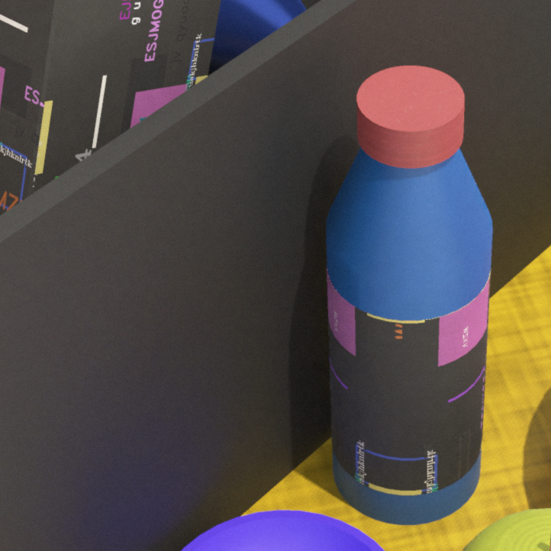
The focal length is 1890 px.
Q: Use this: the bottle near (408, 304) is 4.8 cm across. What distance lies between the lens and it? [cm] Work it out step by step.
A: Actual size ≈ 4.8 cm (from the question)
Endpoints: (327, 295), (489, 295)
Size in pixels = 489 − 327 = 162 px
Depth = focal length × actual size ÷ size in pixels = 1890 × 4.8 ÷ 162 = 56.0 cm
